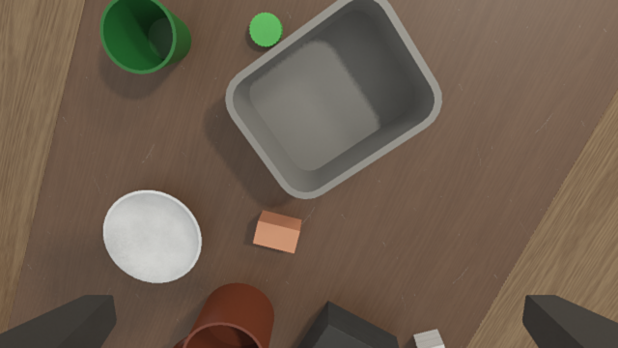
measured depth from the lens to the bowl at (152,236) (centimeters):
49.4
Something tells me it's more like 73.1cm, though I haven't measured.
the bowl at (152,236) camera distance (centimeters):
49.4
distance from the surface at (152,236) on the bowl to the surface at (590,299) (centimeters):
150.6
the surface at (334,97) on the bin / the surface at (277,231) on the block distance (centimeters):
15.7
